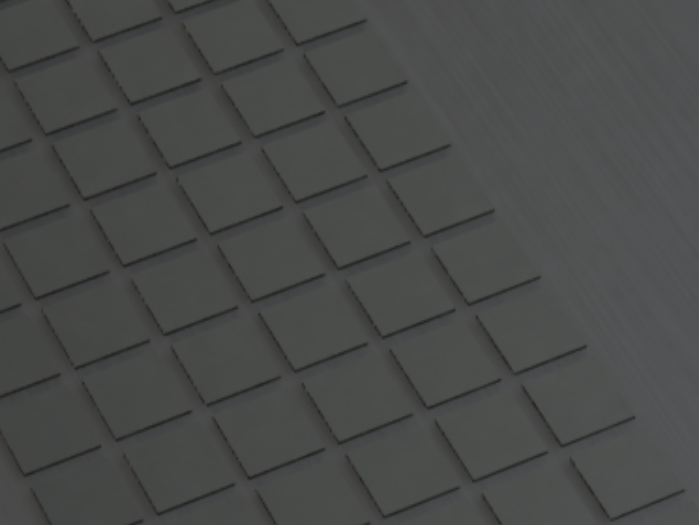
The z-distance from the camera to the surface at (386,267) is 0.723 meters.
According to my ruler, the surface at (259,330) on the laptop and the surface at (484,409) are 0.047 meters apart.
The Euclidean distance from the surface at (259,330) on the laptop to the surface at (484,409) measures 0.047 meters.
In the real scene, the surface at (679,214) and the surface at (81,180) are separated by 0.119 meters, point to point.
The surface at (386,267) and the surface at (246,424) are 0.047 meters apart.
